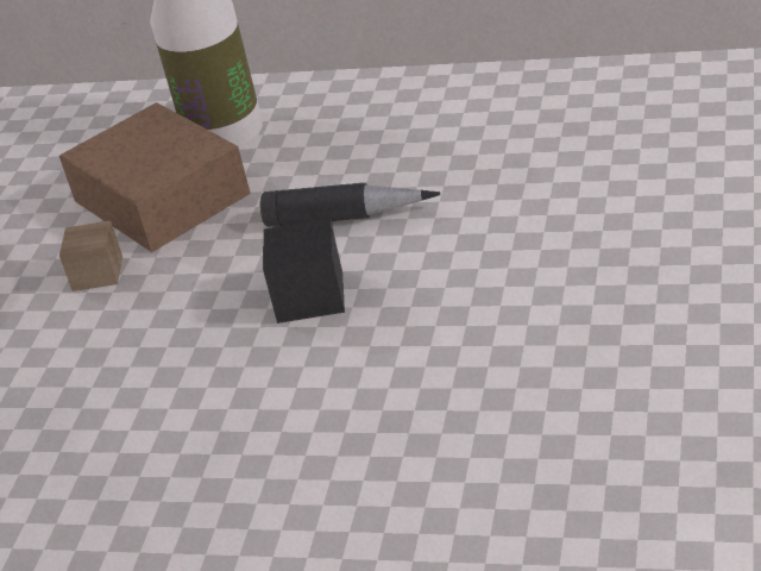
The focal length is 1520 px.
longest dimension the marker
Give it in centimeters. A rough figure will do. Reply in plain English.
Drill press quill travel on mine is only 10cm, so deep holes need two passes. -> Around 9cm long.
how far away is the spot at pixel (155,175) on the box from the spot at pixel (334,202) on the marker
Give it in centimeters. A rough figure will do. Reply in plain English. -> Straight line: 9cm.
